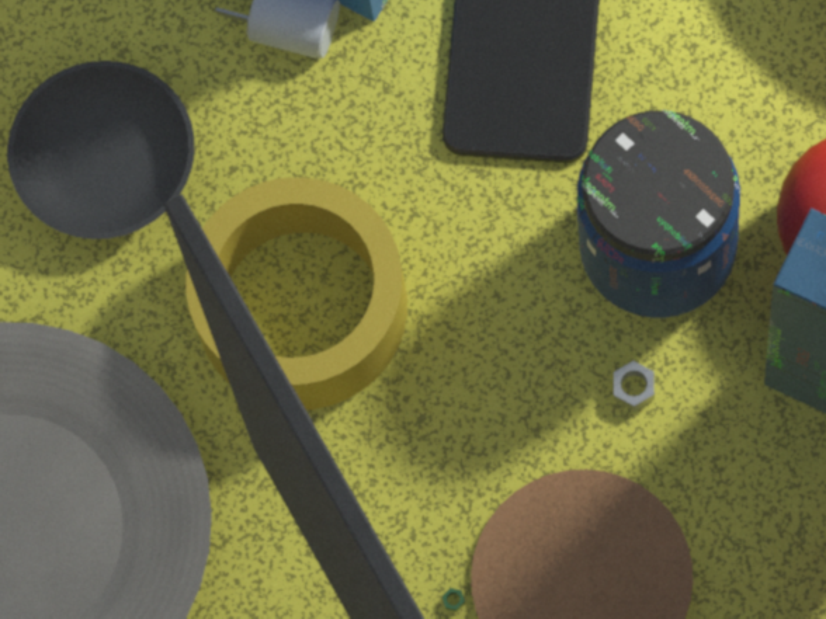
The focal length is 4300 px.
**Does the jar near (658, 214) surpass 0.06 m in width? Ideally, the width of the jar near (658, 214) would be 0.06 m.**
yes

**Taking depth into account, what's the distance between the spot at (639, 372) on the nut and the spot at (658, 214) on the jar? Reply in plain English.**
~0.11 m

